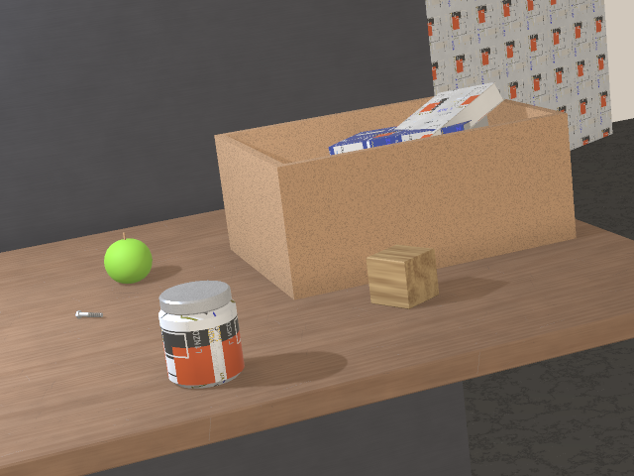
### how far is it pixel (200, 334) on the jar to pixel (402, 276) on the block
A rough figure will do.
0.3 metres

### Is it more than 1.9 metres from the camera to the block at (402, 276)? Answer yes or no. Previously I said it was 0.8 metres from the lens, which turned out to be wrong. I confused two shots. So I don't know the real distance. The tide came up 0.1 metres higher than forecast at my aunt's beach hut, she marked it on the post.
no

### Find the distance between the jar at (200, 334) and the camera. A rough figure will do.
1.4 metres

